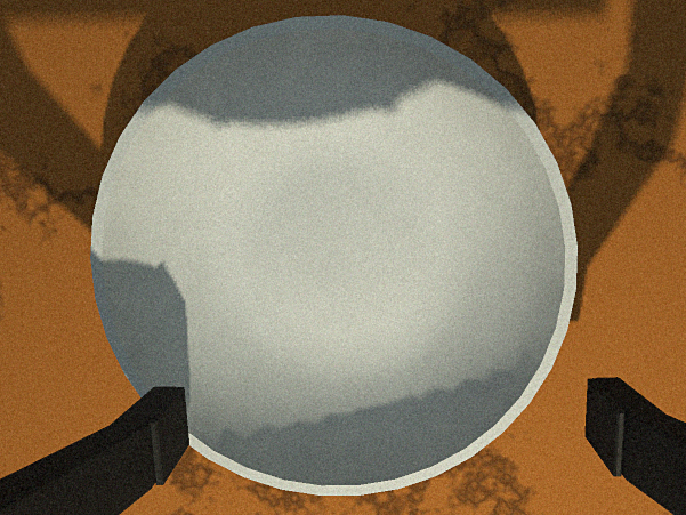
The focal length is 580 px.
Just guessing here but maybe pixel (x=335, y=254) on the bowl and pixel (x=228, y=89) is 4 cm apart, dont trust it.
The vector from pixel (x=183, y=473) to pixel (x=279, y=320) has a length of 6 cm.
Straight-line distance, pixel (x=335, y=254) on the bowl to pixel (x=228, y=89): 5 cm.
